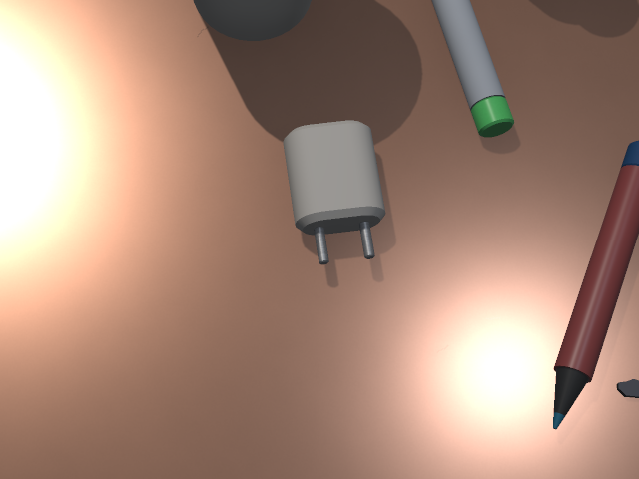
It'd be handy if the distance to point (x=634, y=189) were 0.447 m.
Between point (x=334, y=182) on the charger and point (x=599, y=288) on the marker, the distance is 0.116 m.
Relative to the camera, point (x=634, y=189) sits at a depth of 0.483 m.
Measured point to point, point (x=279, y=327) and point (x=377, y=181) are 0.073 m apart.
